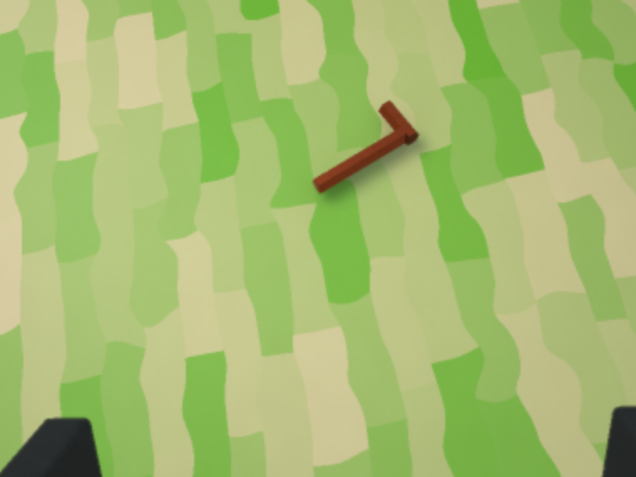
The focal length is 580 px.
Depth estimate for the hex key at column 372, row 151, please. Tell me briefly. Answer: Approximately 25.4 cm.
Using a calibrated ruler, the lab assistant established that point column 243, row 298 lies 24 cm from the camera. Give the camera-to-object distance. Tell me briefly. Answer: It's 24 cm away.
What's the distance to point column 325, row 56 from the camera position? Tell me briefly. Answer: Depth: 29 cm.
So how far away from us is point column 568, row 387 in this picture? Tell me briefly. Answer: 21.2 cm.
